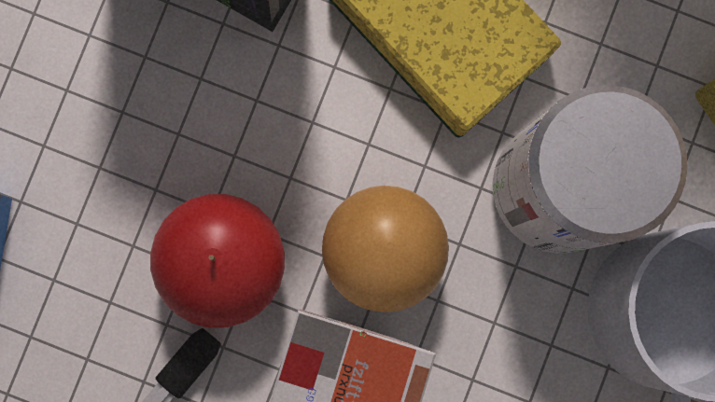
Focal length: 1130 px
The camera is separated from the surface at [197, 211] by 56.9 cm.
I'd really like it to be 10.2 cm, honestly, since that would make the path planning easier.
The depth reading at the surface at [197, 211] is 56.9 cm.
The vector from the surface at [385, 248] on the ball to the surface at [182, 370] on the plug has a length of 13.5 cm.
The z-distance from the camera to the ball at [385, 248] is 56.1 cm.
